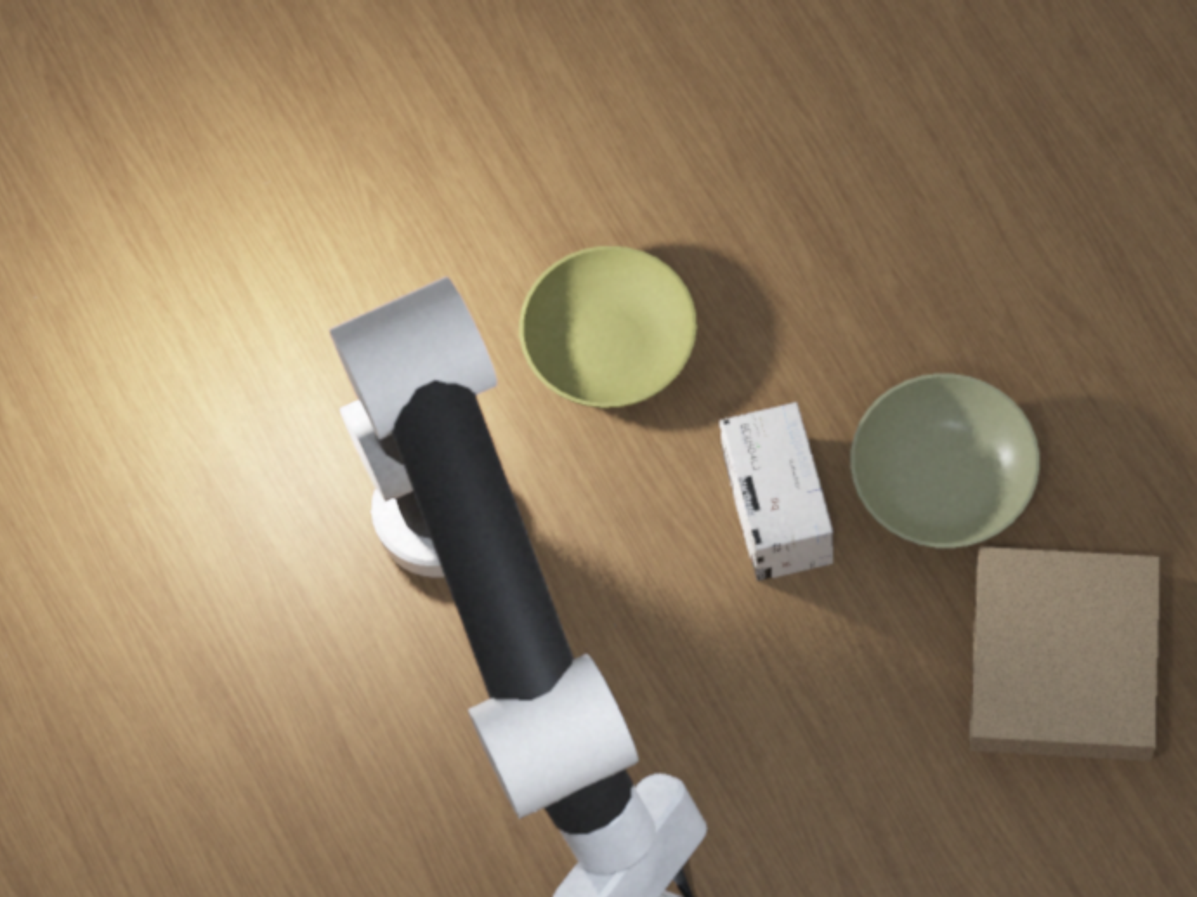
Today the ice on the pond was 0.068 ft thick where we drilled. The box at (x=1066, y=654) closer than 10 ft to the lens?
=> Yes
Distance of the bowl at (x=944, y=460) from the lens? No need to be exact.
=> About 9 ft
